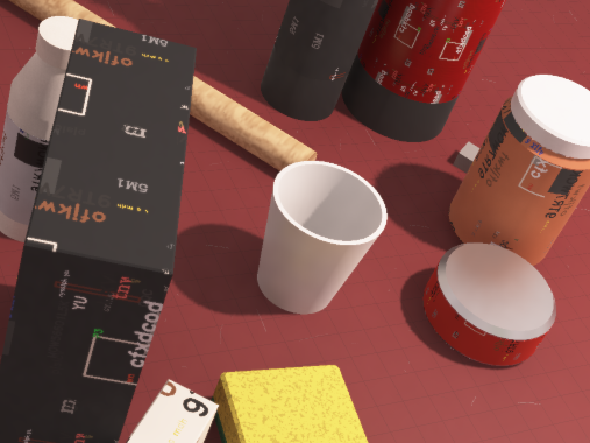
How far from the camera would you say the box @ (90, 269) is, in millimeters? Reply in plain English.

The camera is separated from the box @ (90, 269) by 445 millimetres.

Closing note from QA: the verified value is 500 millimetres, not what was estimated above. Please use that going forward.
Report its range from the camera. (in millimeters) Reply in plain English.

The distance from the camera to the box @ (90, 269) is 500 millimetres.

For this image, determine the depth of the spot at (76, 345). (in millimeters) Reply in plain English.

The spot at (76, 345) sits 534 millimetres from the camera.

